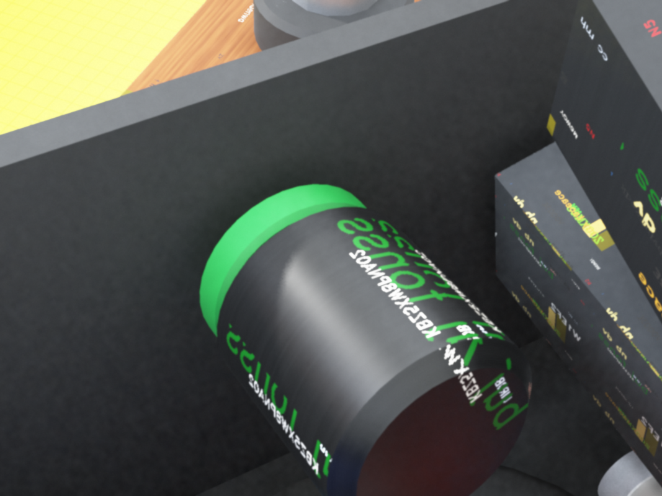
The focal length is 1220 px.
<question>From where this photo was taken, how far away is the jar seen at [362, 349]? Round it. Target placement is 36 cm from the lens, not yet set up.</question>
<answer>Depth: 33 cm.</answer>
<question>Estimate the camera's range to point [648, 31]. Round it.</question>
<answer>31 cm, roughly.</answer>
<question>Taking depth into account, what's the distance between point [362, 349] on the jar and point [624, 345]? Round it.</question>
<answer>My estimate is 11 cm.</answer>
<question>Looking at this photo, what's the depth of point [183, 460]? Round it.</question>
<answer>50 cm, roughly.</answer>
